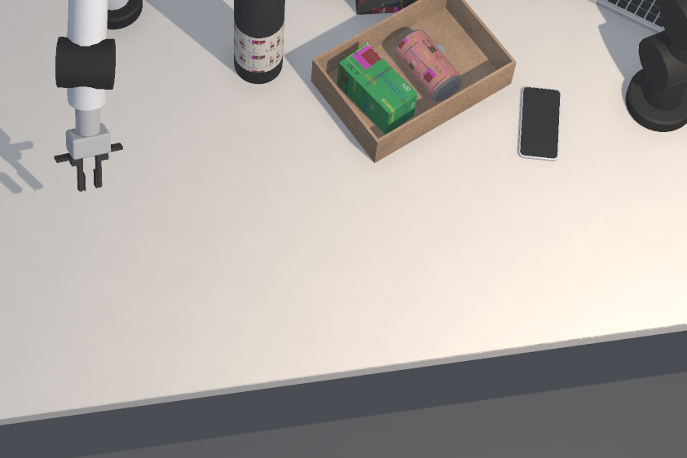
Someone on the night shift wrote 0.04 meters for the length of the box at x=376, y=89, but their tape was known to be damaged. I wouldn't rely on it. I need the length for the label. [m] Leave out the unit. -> 0.15
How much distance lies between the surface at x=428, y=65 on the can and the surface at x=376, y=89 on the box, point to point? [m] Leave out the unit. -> 0.11
